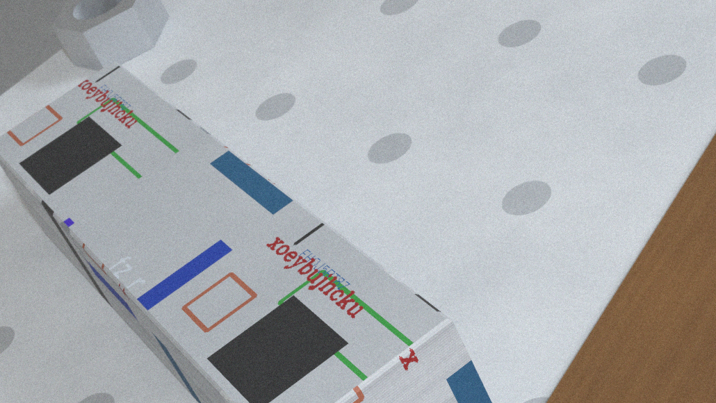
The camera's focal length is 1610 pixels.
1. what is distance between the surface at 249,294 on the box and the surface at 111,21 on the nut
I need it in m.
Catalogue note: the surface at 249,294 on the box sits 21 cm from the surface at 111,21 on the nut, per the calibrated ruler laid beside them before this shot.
0.21 m
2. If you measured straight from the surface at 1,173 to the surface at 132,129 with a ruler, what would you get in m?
0.104 m
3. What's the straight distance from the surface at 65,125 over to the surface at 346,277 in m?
0.137 m
